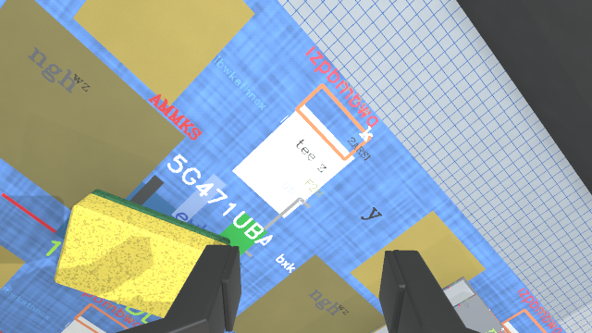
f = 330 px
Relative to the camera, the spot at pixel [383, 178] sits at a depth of 0.214 meters.
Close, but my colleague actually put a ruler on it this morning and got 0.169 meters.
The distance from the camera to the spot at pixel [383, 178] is 0.169 meters.
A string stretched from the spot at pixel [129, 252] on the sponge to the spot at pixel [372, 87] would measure 0.608 meters.
